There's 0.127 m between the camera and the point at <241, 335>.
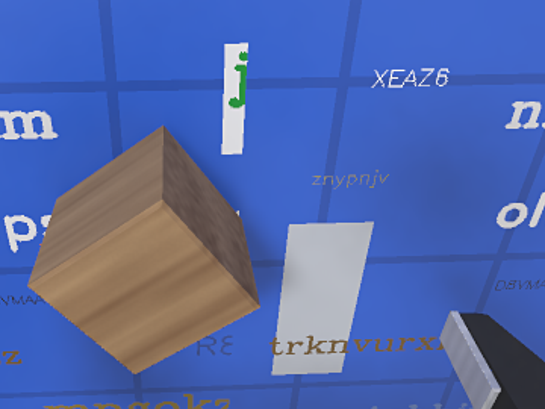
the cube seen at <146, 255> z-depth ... 0.076 m
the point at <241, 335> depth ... 0.127 m
